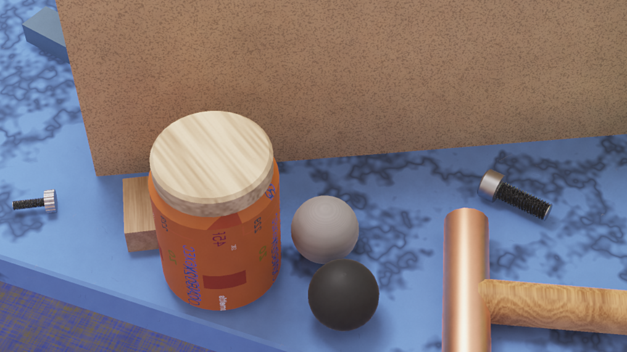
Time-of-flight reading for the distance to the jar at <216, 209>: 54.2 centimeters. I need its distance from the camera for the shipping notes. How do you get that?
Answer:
Depth = 54.2 cm (from the question)
There's nothing to calculate: the depth is 54.2 cm.
